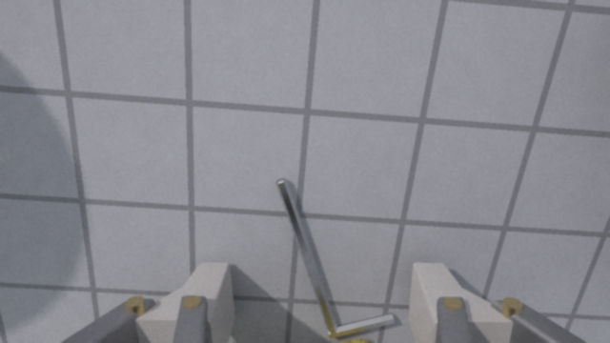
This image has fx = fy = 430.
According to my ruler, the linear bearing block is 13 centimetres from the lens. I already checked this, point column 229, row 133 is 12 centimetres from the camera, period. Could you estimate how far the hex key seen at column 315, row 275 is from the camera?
roughly 13.5 centimetres
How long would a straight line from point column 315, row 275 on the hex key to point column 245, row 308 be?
roughly 2.8 centimetres
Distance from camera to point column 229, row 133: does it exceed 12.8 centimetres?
no
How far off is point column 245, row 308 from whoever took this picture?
roughly 14.3 centimetres
